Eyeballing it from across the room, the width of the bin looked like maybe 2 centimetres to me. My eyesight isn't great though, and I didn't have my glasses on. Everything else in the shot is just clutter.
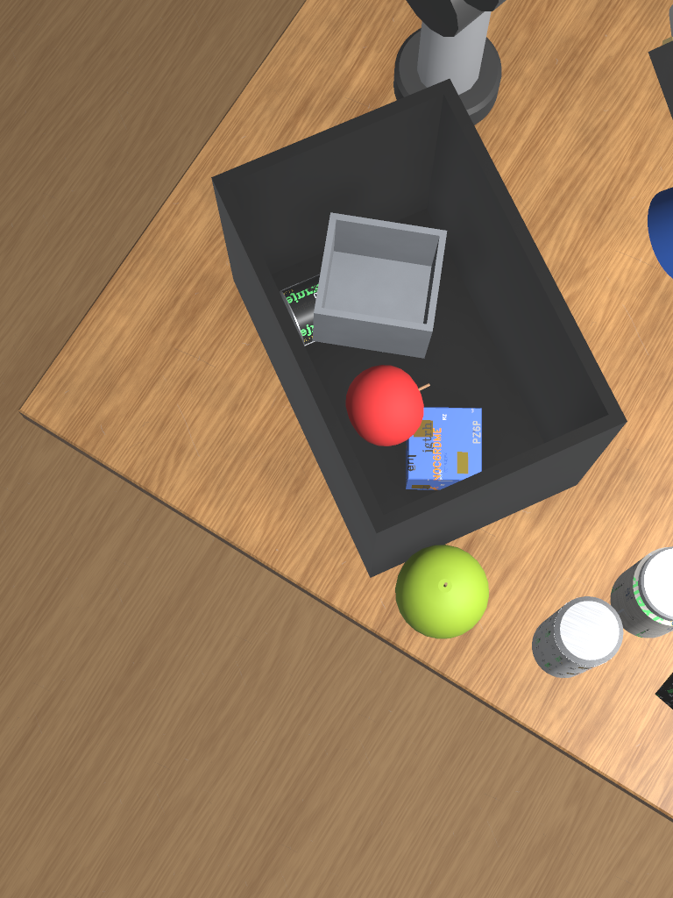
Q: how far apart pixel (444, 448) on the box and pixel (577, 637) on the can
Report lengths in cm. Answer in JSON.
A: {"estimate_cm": 21.1}
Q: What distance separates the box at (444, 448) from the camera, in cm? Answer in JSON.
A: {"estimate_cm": 116.9}
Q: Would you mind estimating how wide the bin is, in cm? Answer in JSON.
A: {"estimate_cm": 9.6}
